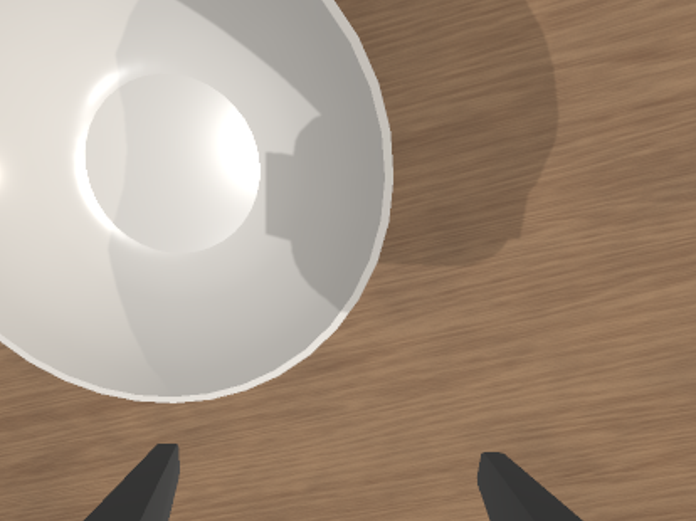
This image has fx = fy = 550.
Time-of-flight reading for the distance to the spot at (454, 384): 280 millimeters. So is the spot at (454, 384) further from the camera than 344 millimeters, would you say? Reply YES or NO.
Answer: NO
